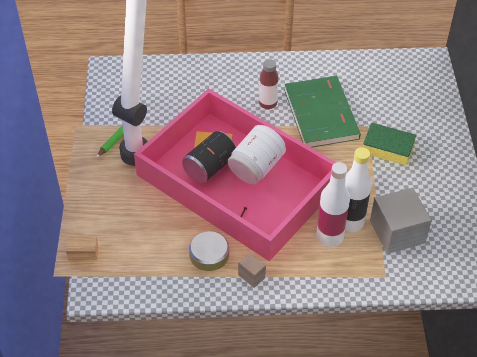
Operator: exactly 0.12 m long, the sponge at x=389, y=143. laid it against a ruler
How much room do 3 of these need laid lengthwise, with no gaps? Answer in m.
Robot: 0.36 m.
